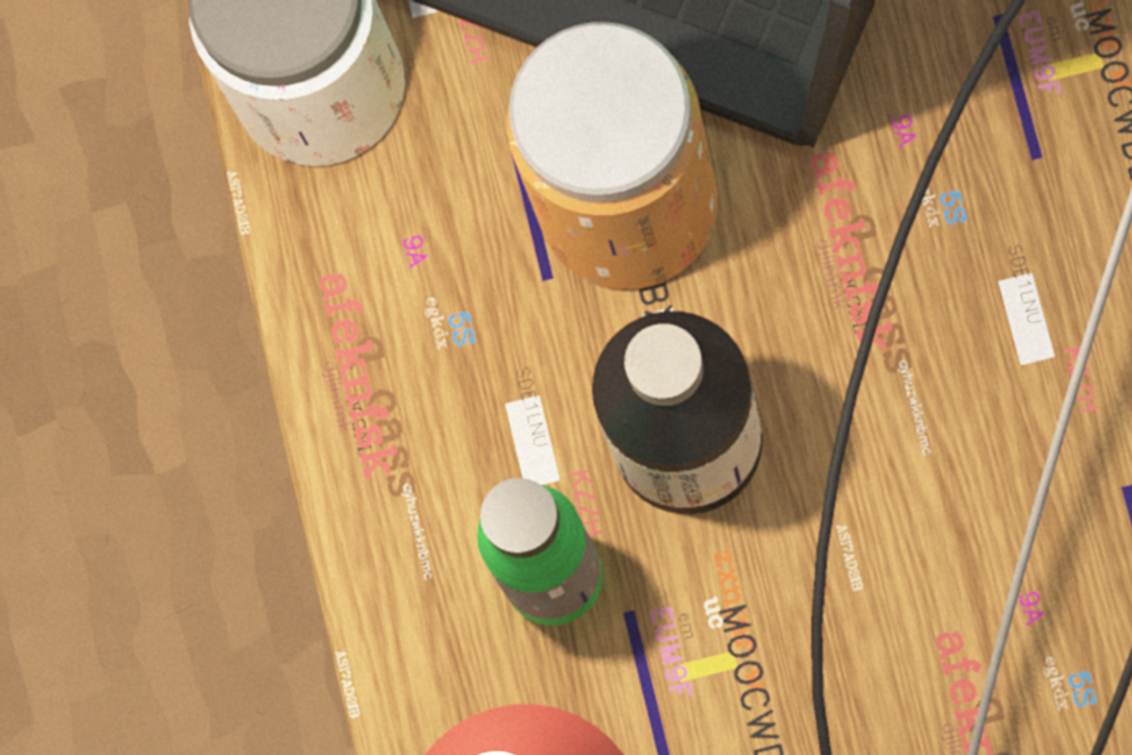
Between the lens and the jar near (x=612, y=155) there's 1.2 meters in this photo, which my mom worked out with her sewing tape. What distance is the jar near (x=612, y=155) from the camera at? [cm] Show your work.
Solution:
Distance from the camera ≈ 120.0 cm (as stated)
Answer: 120.0 cm
